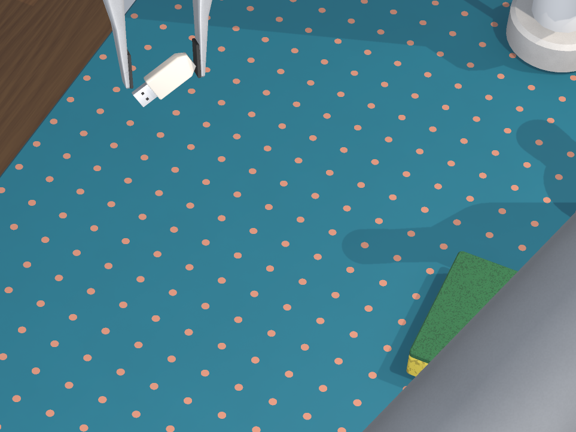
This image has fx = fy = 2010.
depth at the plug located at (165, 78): 1.31 metres
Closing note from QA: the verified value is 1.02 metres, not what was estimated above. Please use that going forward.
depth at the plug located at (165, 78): 1.02 metres
